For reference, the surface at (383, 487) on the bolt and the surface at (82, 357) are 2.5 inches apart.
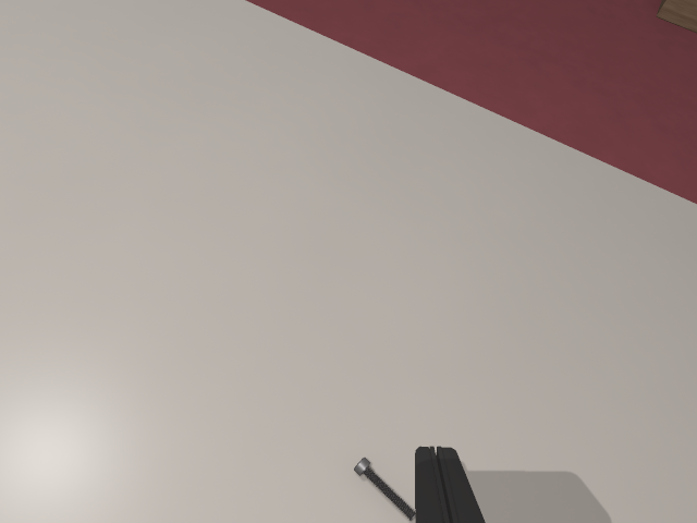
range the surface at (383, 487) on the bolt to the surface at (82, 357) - 2.5 inches
